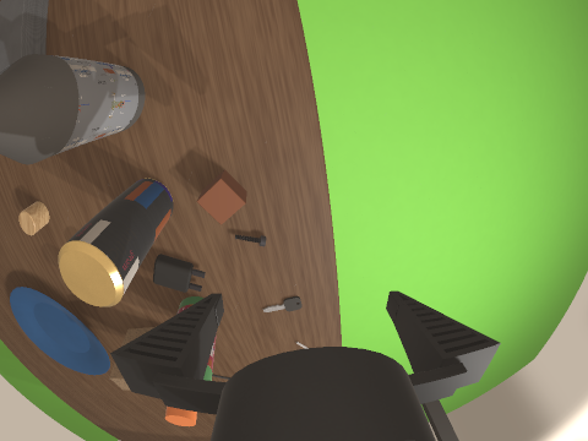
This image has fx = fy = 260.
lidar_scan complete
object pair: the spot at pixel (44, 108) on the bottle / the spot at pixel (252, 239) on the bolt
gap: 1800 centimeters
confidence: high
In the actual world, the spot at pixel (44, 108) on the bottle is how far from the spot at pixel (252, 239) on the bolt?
I think there's been a mix-up: it looks like 22.3 centimeters, not 1800 centimeters.
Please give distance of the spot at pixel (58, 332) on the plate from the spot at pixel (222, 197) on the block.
Somewhere around 44.2 centimeters.
